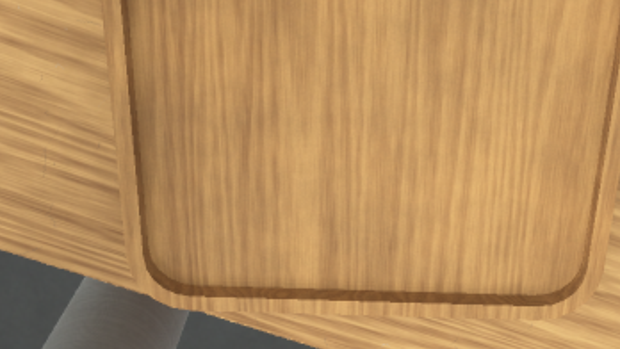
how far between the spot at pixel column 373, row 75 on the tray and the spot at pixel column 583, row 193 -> They're about 0.112 meters apart.
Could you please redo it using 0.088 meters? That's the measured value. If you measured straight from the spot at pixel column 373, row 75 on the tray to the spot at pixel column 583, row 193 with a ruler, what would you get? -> Straight line: 0.088 meters.
